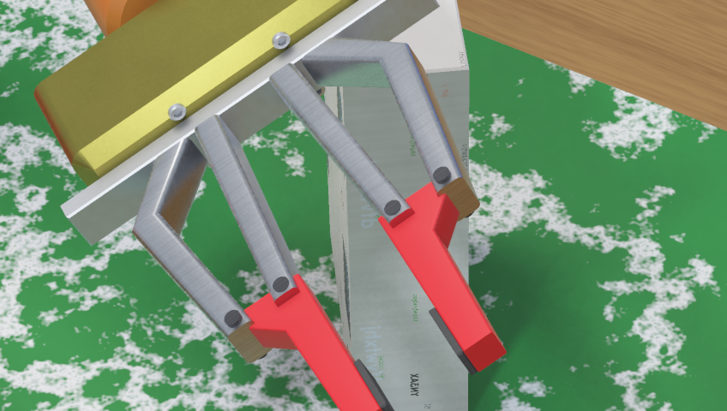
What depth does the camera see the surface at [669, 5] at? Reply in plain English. The camera is separated from the surface at [669, 5] by 210.1 centimetres.
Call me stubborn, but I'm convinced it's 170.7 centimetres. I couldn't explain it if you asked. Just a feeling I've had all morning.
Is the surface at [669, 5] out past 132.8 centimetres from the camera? Yes
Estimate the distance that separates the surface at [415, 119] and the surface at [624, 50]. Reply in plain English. Going straight from the surface at [415, 119] to the surface at [624, 50] covers 129.1 centimetres.
